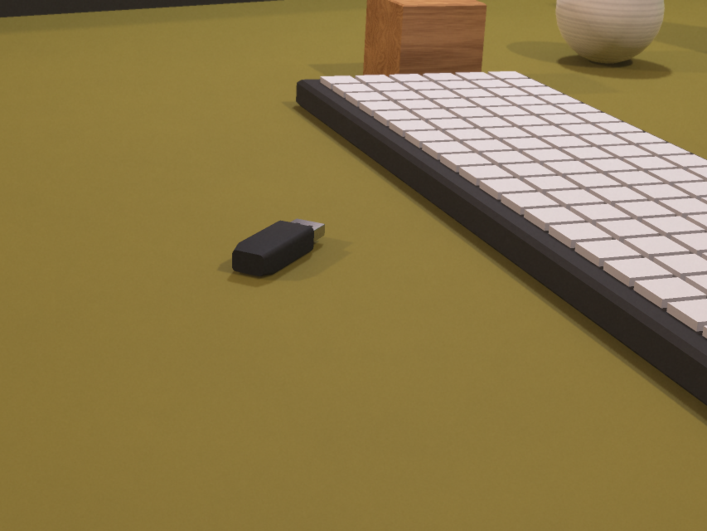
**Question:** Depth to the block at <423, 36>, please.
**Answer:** 73.2 cm.

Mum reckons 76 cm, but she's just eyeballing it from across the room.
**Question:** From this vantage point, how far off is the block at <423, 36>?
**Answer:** 73.2 cm.

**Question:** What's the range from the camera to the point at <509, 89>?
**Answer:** 69.1 cm.

